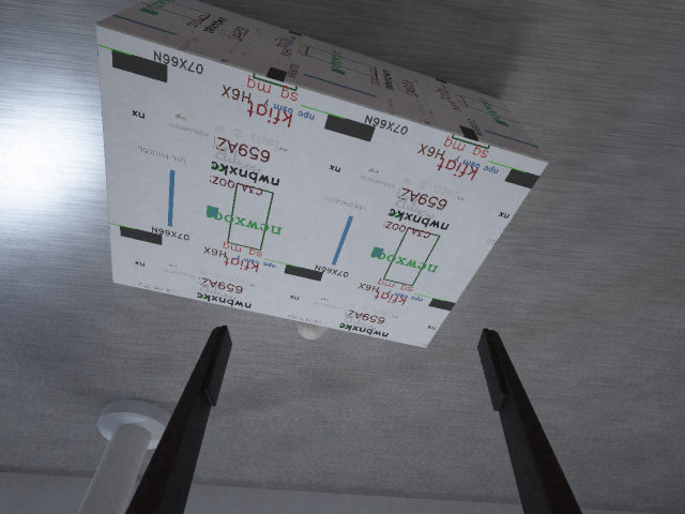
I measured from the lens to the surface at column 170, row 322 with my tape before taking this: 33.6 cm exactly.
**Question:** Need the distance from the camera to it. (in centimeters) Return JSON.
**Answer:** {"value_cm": 33.6}

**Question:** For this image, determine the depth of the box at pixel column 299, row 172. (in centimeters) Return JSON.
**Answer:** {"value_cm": 17.1}

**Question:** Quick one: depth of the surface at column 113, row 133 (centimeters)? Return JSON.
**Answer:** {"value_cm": 16.1}

